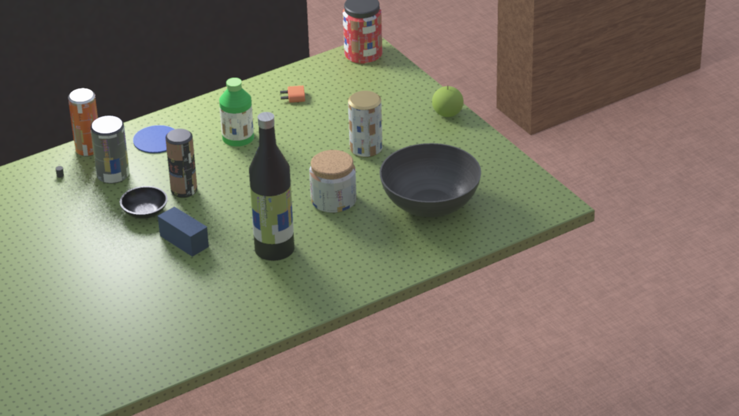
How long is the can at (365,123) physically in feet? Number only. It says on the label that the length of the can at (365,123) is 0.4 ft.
0.4

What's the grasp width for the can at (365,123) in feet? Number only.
0.2

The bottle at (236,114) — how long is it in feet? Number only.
0.4

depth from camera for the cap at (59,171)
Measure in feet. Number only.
12.3

